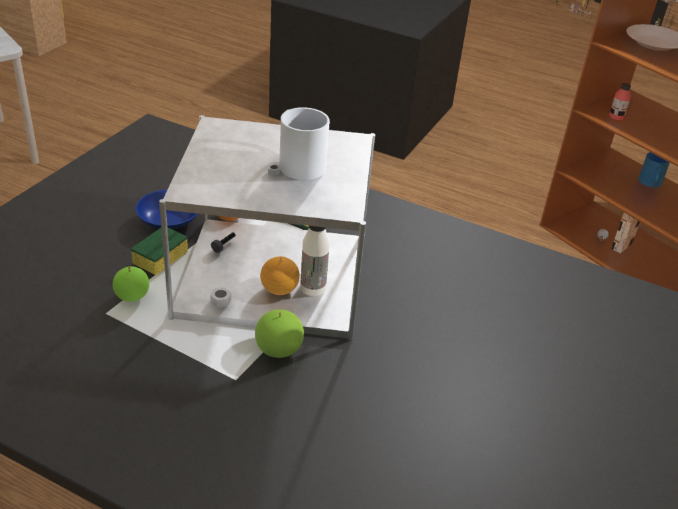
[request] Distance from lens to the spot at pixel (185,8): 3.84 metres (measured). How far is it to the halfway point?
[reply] 1.92 metres
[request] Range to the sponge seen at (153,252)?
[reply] 1.28 metres
